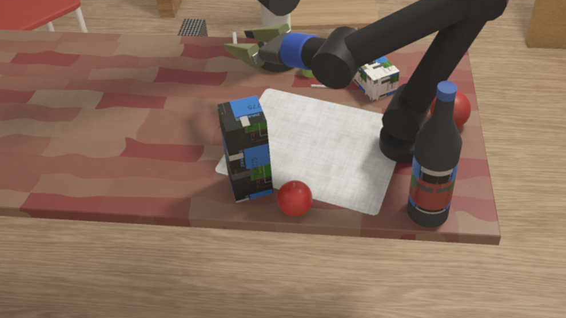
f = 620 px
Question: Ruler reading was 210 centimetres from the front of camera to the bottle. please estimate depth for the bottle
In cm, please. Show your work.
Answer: Depth = 210.0 cm (your figure)
So the depth is 210.0 cm.
